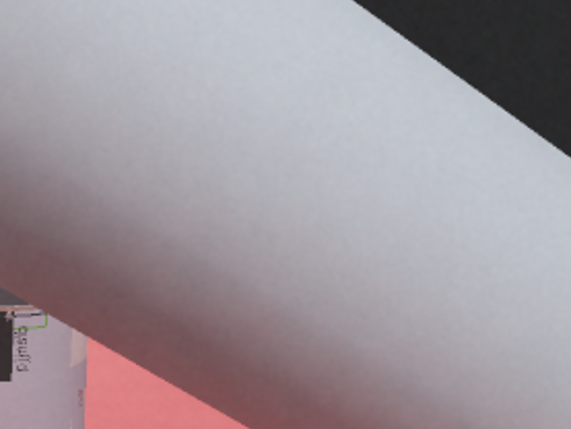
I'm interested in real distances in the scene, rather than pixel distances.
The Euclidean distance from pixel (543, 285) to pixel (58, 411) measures 39.3 centimeters.
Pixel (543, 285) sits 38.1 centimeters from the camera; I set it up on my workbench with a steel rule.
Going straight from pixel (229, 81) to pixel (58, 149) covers 2.9 centimeters.
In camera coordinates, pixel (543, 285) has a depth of 38.1 centimeters.
